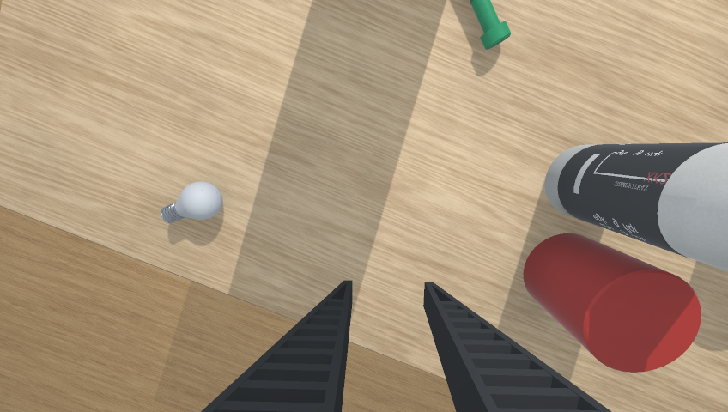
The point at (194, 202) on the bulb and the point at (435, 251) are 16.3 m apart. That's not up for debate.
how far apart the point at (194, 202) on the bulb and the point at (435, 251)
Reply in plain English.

It looks closer to 16.3 centimeters, so I'd double-check that 16.3 m.

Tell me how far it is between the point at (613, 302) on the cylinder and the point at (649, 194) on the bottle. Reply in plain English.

5.7 centimeters

